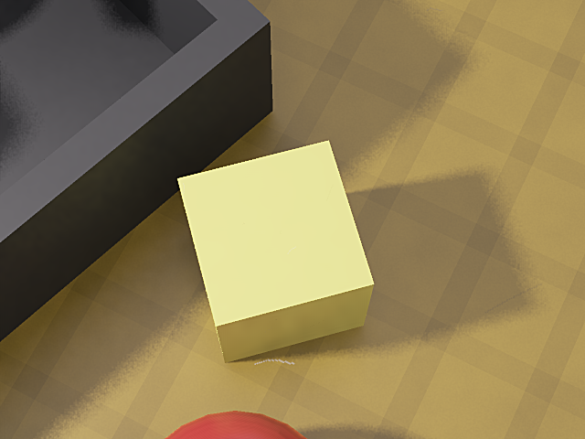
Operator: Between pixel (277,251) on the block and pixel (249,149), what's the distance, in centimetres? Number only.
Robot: 8.8
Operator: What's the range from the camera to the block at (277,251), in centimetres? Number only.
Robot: 38.8
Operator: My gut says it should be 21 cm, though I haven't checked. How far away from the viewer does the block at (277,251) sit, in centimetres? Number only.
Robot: 38.8
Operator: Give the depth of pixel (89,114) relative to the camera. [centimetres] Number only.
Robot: 46.6
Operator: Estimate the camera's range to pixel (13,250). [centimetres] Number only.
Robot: 38.2
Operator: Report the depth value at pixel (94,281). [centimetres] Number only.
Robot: 44.4
